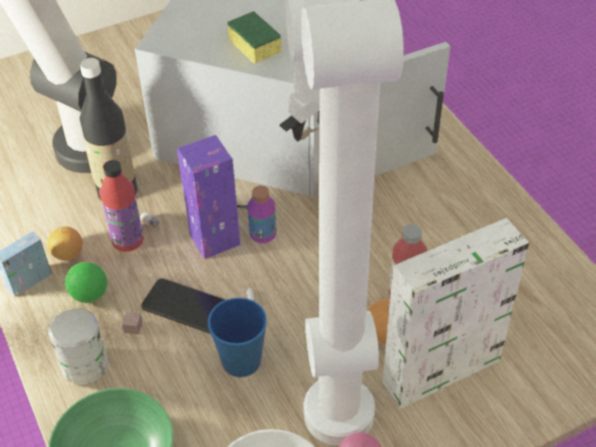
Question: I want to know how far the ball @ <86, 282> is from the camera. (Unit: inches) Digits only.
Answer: 63

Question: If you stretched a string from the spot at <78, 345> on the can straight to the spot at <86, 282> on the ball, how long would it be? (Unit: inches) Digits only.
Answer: 6

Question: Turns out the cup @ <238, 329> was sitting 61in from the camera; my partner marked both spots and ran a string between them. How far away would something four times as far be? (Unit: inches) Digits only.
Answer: 244

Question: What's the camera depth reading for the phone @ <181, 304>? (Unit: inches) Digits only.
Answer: 64

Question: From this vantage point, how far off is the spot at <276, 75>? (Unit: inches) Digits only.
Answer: 64

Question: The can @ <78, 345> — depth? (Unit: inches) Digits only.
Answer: 57

